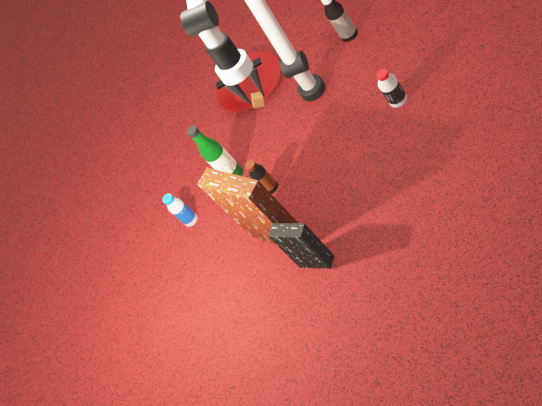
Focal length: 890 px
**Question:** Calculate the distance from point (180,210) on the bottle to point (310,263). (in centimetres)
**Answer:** 45

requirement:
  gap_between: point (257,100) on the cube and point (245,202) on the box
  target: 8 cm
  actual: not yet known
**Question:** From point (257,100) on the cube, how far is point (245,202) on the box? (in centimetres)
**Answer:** 25

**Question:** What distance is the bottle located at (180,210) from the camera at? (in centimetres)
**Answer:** 251

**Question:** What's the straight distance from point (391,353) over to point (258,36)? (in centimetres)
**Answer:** 123

